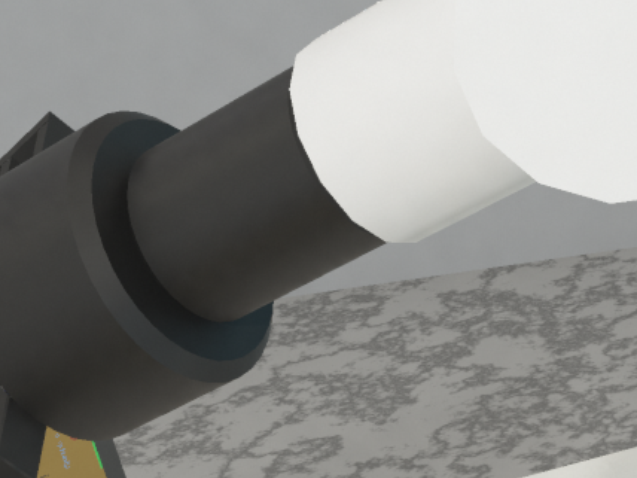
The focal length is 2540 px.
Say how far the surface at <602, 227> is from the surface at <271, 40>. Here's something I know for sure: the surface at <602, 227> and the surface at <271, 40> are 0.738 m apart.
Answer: 0.738 m
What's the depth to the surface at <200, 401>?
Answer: 4.702 m
